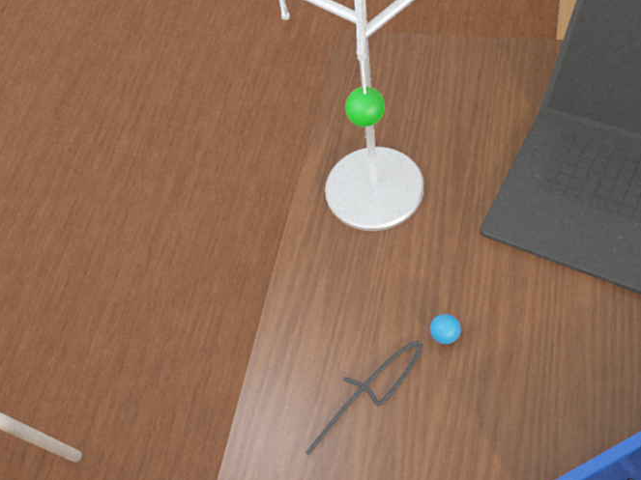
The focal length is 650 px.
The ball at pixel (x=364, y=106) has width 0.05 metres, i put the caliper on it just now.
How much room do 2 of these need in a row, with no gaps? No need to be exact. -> 0.1 metres
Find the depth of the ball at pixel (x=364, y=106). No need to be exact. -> 0.84 metres
